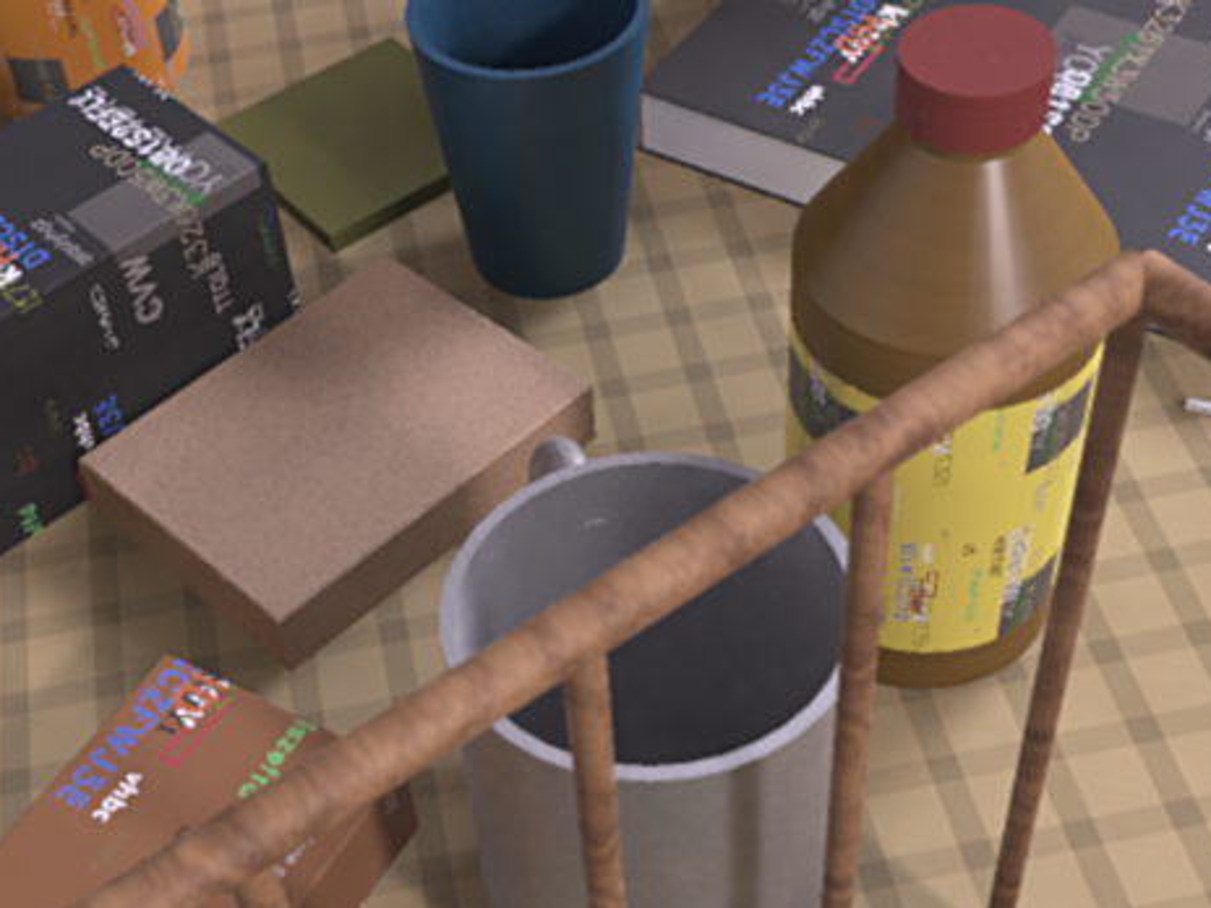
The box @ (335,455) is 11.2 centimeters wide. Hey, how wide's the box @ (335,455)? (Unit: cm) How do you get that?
Real size = 11.2 cm (your figure)
There's nothing to calculate: the width is 11.2 cm.
